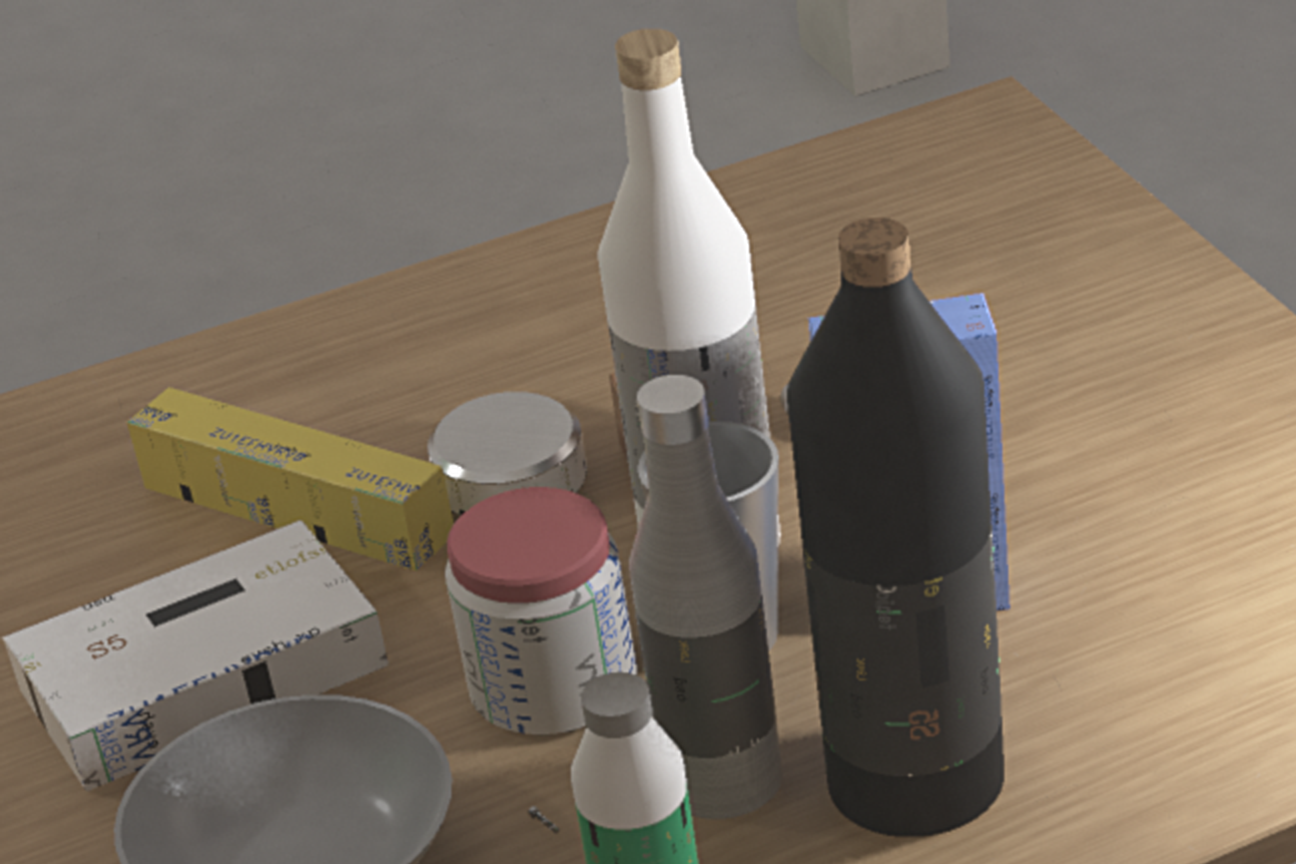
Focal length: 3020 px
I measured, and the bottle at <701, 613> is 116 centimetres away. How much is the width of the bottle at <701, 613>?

5 centimetres

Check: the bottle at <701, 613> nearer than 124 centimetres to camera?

yes

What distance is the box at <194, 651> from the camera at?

128 centimetres

